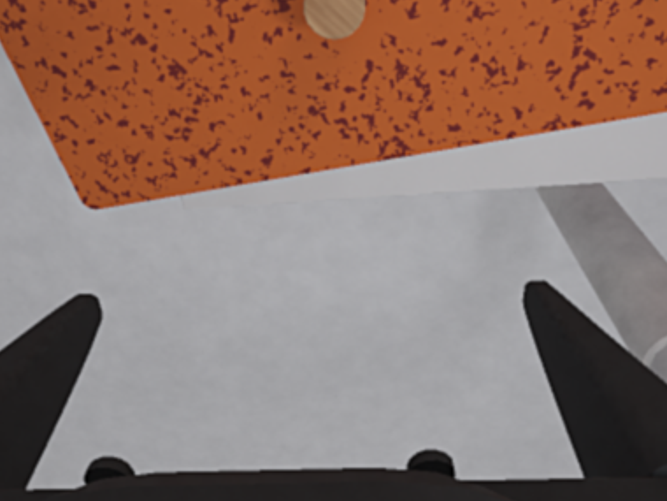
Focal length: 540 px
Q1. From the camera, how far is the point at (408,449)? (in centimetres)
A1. 169 centimeters

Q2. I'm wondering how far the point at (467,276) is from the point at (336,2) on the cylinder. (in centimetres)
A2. 105 centimeters

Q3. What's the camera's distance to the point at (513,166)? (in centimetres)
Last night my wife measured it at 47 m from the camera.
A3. 47 m can't be right. It looks like about 47 centimeters.

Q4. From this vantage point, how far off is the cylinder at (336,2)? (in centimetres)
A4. 34 centimeters

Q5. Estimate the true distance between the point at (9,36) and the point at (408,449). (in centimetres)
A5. 155 centimeters

